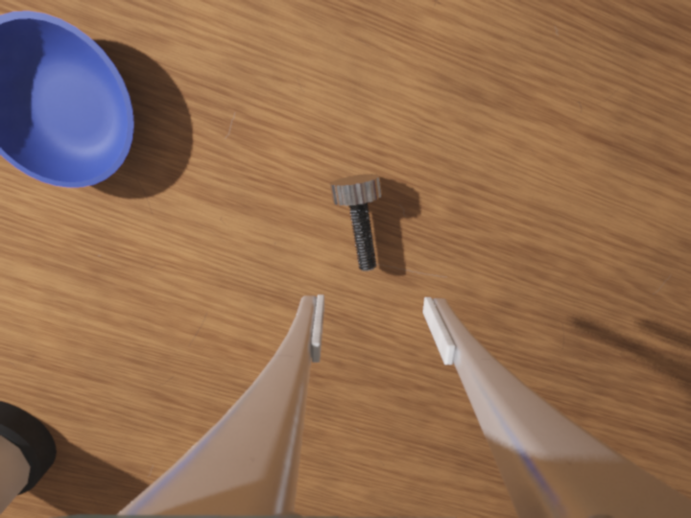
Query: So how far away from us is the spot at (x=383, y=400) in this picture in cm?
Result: 29.2 centimetres
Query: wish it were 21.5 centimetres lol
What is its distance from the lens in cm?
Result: 29.2 centimetres
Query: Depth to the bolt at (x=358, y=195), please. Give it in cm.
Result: 20.3 centimetres
